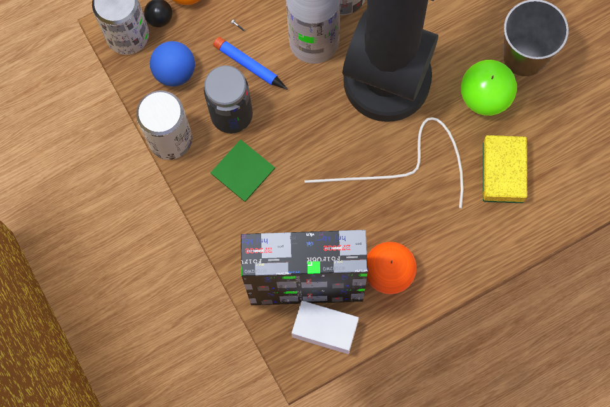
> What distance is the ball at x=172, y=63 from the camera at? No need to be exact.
The ball at x=172, y=63 sits 1.8 metres from the camera.
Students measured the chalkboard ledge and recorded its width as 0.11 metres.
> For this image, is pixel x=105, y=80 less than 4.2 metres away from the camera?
Yes
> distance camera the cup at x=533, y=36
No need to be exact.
Relative to the camera, the cup at x=533, y=36 sits at a depth of 1.8 metres.
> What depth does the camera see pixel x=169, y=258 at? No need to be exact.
The camera is separated from pixel x=169, y=258 by 2.6 metres.
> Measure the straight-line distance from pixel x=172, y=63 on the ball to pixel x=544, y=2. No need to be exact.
From pixel x=172, y=63 on the ball to pixel x=544, y=2 it is 0.5 metres.
